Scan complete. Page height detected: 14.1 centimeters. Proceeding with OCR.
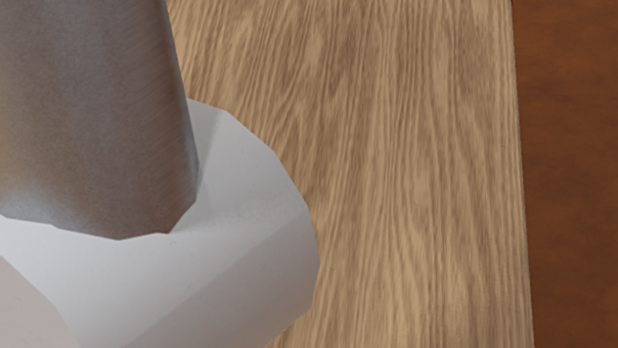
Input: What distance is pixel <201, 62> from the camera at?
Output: It's about 99 centimeters away.
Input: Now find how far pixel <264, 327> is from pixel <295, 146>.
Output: I'd say 39.2 centimeters.
